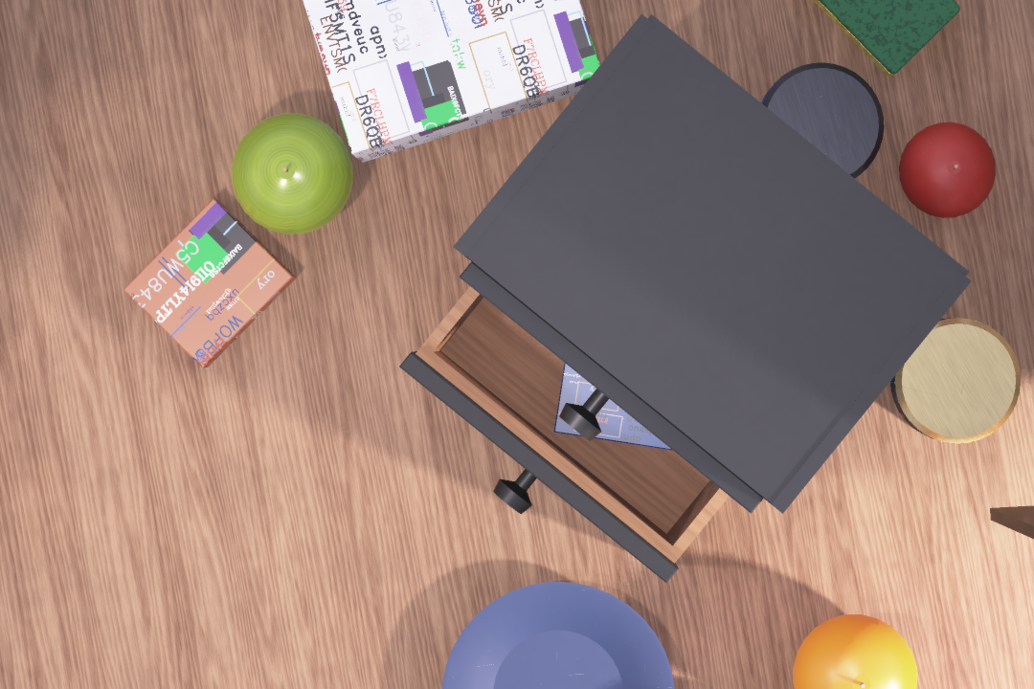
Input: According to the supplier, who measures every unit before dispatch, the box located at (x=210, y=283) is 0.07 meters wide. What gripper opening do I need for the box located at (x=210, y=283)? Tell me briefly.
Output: 0.07 meters wide.
